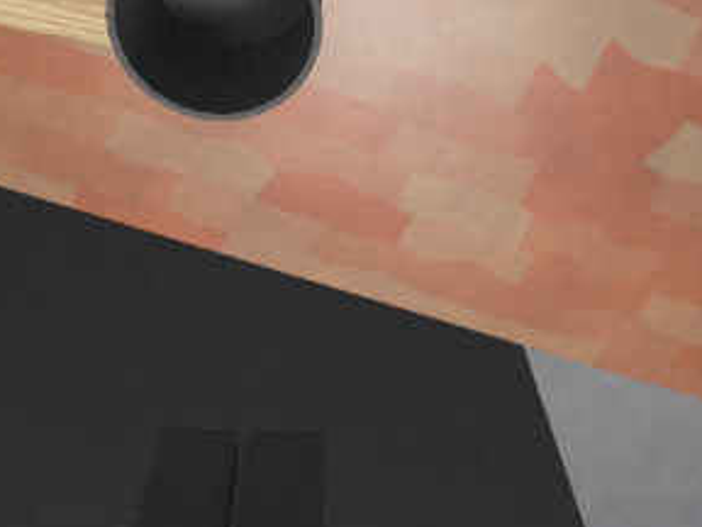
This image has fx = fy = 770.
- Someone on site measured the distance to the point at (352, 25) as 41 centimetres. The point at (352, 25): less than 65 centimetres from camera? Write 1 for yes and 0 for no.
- 1
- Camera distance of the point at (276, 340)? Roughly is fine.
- That's 91 centimetres.
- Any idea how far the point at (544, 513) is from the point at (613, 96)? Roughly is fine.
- It comes to 57 centimetres.
